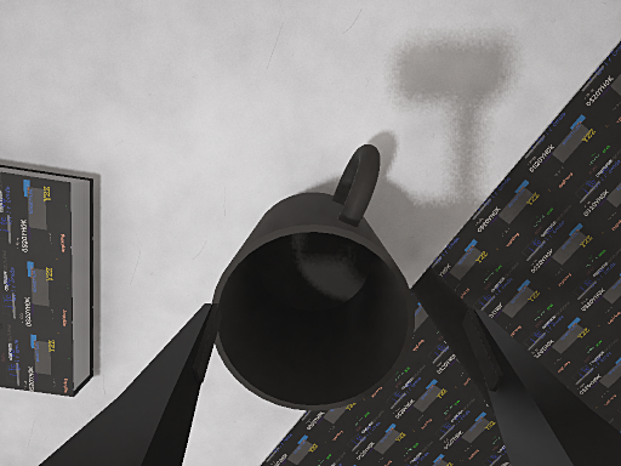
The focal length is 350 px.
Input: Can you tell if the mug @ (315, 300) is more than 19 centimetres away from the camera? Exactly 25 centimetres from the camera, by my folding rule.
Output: yes
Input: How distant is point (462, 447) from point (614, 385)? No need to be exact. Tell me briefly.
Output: I get 52 centimetres.
